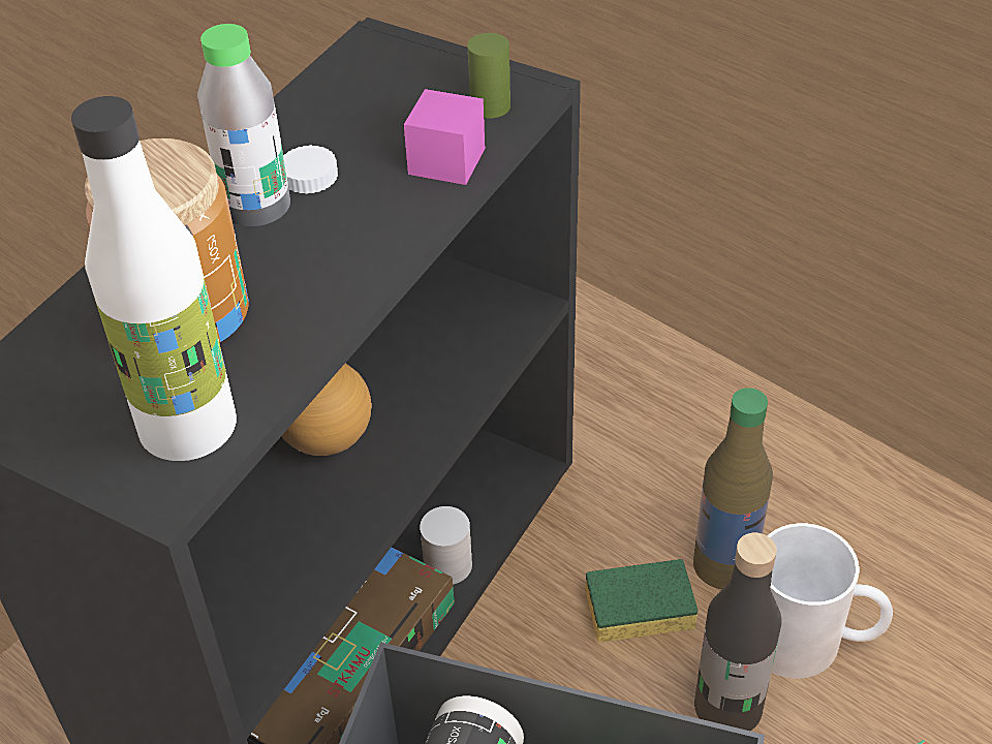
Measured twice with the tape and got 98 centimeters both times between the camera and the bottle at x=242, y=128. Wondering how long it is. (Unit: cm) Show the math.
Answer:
Depth ≈ 98.0 cm (your figure)
Edges: (221, 25), (261, 225)
Size in the image = sqrt((261 - 221)^2 + (225 - 25)^2) = 204 px
Focal length ≈ 1410 px
Physical size = depth * size in the image / focal length = 98.0 * 204 / 1410 = 14.2 cm
